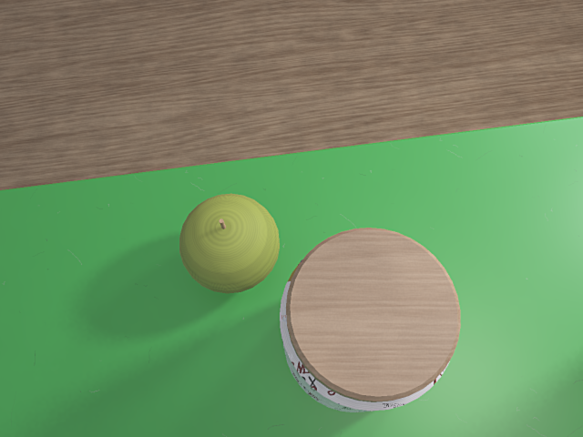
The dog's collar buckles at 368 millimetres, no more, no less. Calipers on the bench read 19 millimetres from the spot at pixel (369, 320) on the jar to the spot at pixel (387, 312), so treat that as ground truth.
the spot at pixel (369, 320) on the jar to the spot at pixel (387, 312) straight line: 19 millimetres
